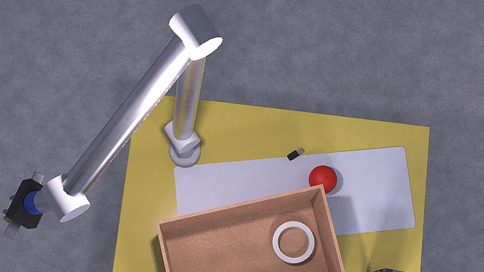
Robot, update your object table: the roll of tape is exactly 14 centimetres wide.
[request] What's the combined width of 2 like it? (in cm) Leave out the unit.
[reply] 28
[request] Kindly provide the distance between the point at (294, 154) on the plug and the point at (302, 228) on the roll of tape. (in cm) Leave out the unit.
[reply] 26
